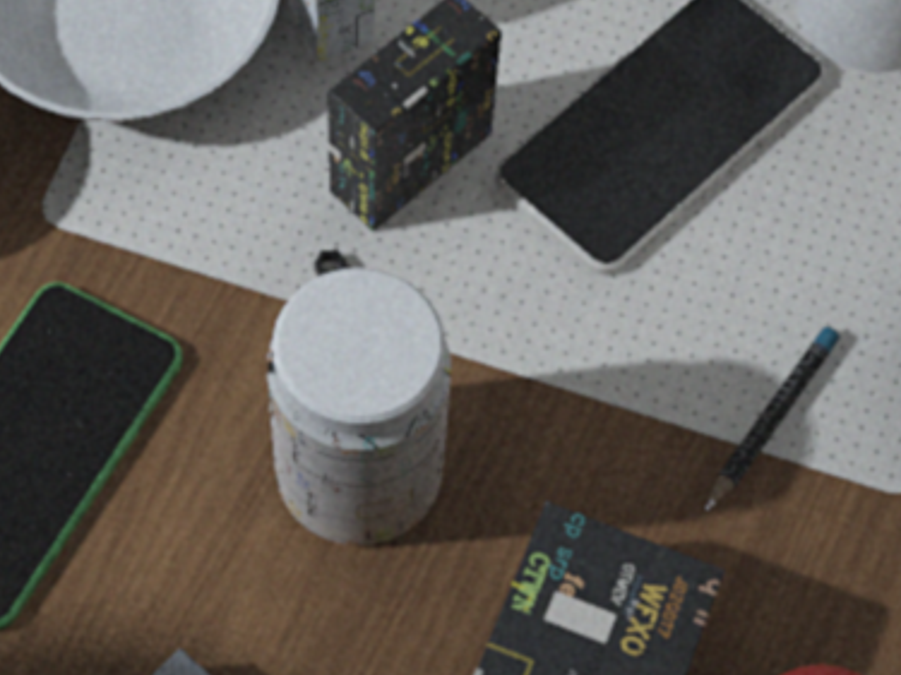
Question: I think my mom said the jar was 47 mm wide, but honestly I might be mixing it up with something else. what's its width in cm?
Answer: 6.4 centimetres

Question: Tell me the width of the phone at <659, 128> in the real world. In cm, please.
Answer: 7.2 centimetres

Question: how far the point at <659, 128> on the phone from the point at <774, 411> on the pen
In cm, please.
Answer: 14.4 centimetres

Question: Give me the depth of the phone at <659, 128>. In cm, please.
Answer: 98.8 centimetres

